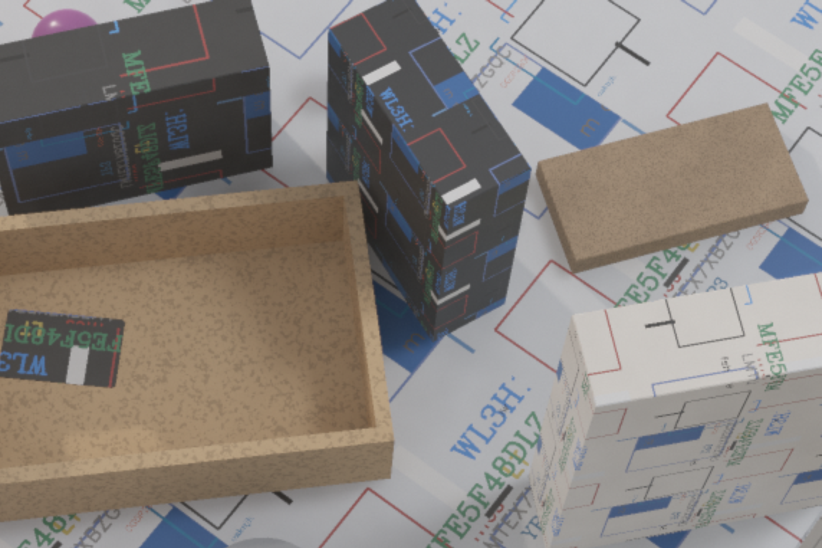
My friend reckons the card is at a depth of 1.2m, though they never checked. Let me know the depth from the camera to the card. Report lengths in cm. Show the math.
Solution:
True size ~ 8.5 cm
Edges: (3, 342), (120, 354)
Size in pixels = sqrt((120 - 3)**2 + (354 - 342)**2) = 118 px
Focal length ~ 2160 px
Distance from the camera = focal length * true size / size in pixels = 2160 * 8.5 / 118 = 155.6 cm
